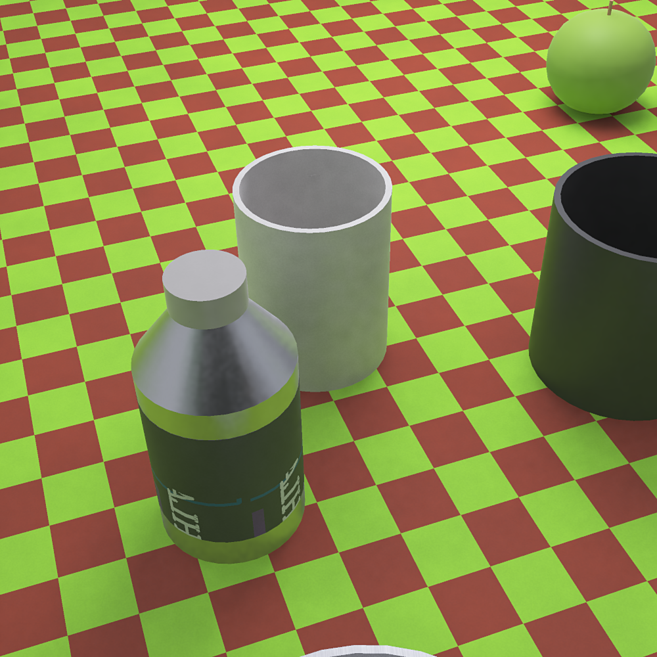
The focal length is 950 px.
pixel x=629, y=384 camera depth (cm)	44
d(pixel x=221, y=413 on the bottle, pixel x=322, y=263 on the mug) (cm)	11
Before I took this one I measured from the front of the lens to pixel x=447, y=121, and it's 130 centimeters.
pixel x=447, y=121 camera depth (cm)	130
